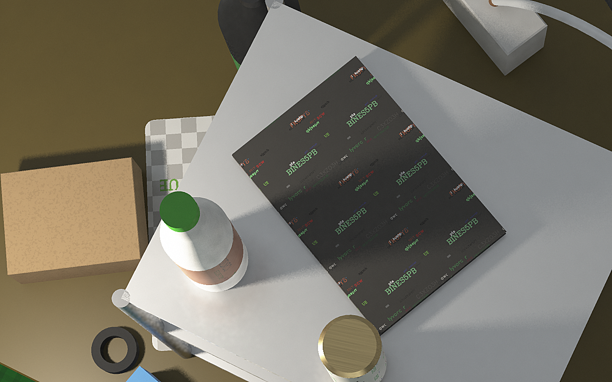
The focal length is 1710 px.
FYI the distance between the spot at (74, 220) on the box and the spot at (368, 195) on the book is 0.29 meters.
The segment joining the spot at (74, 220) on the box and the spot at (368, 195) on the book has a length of 0.29 meters.
